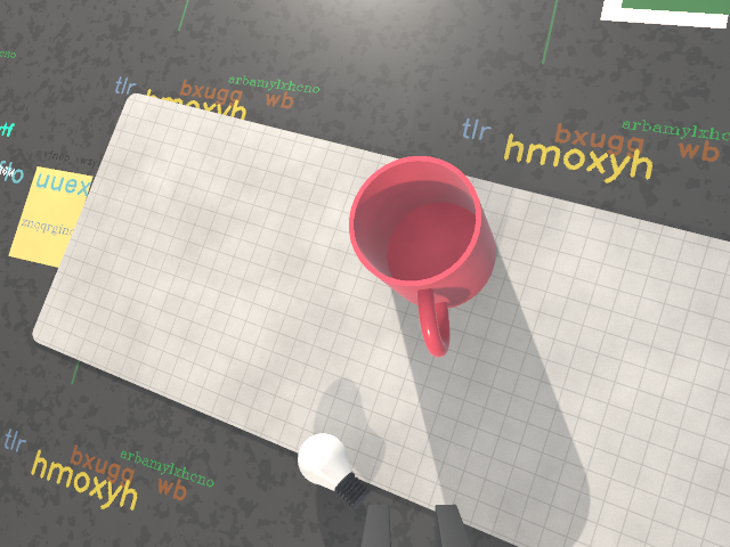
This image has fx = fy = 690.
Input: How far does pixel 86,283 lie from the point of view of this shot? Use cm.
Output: 54.7 centimetres
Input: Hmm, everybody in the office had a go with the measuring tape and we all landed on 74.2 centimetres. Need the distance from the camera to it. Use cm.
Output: 74.2 centimetres
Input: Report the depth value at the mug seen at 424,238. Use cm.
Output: 64.1 centimetres
